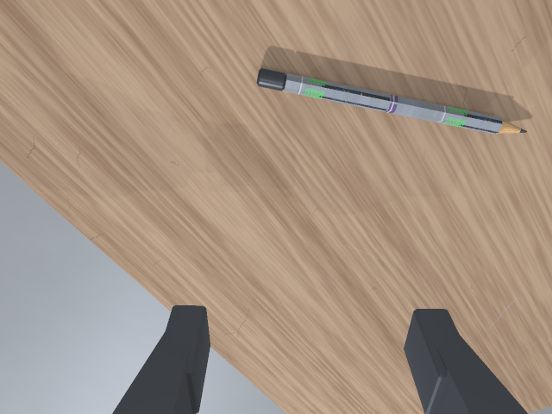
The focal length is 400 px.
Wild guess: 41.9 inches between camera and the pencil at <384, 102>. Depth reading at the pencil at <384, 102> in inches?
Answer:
Somewhere near 6.3 inches.
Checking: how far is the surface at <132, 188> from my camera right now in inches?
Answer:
Depth: 7.6 inches.
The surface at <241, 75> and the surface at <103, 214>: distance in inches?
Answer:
I get 3.9 inches.
